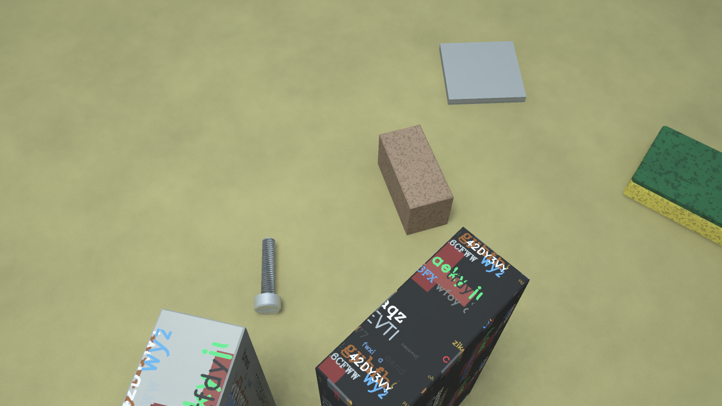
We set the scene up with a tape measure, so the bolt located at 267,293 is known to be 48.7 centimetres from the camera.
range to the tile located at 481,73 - 62.3 centimetres
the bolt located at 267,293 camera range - 48.7 centimetres
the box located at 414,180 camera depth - 51.5 centimetres
